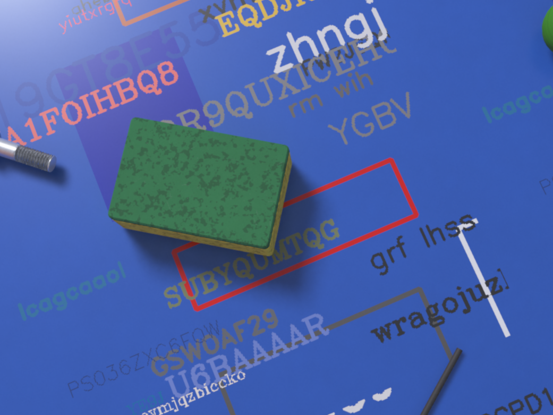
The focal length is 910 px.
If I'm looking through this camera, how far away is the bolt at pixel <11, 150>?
Approx. 60.7 cm.

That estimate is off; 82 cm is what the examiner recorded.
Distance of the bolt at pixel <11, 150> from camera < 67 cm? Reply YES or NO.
NO.

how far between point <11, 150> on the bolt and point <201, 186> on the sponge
Approx. 18.3 cm.

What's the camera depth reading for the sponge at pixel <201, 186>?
Approx. 77.1 cm.

